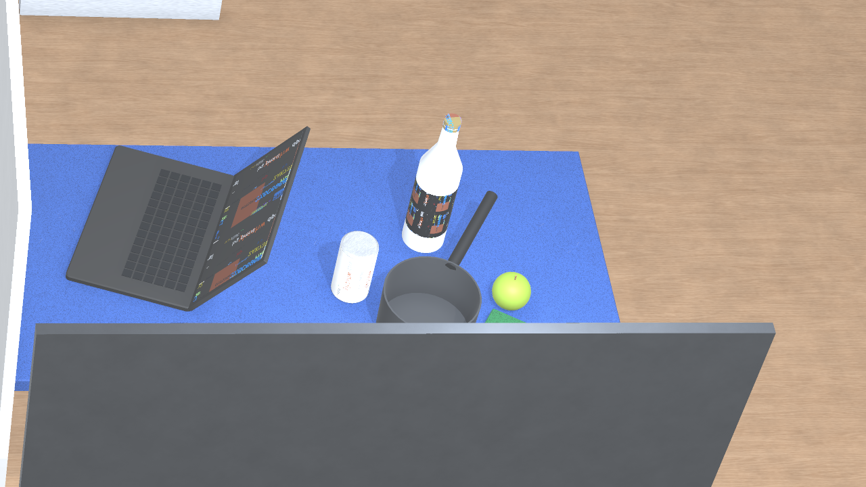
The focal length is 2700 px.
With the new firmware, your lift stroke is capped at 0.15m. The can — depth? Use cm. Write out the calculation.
Actual span ≈ 6.5 cm
Opposite edges: (336, 262), (373, 271)
Span in pixels = √((373 - 336)² + (271 - 262)²) = 38 px
Depth = focal length × actual span / span in pixels = 2700 × 6.5 / 38 = 461.8 cm
